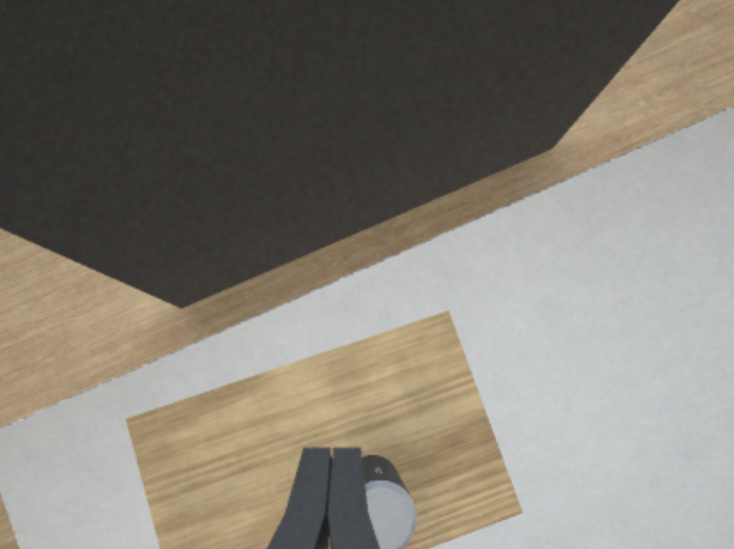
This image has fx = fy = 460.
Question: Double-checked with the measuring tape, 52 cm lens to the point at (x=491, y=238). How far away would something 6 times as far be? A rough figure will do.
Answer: That would be 312 cm.

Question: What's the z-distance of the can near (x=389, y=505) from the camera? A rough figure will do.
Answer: The depth is 32 cm.

